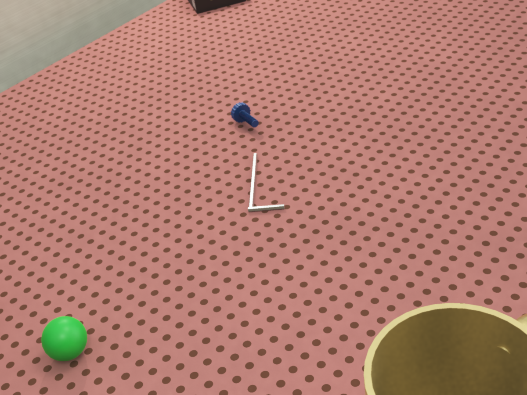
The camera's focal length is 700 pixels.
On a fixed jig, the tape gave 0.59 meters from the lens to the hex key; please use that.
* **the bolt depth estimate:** 0.67 meters
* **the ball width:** 0.03 meters
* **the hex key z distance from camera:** 0.59 meters
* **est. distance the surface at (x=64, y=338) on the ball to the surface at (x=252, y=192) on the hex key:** 0.2 meters
